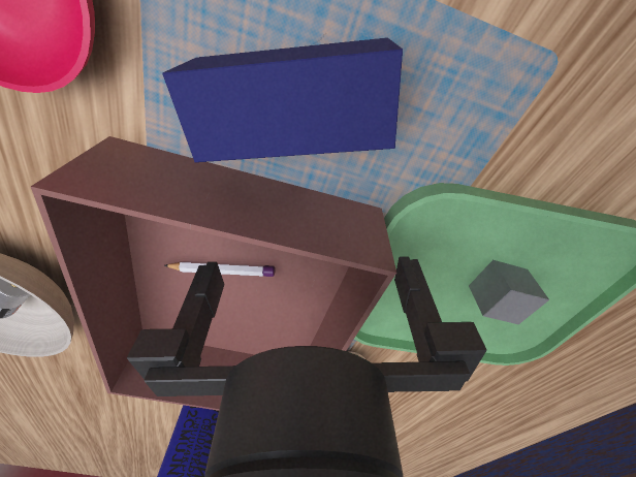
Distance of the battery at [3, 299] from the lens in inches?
Approximately 9.8 inches.

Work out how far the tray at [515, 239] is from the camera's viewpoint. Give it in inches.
Approximately 8.8 inches.

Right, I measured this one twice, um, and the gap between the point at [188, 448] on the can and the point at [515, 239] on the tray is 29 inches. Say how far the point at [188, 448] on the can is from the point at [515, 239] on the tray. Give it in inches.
29 inches.

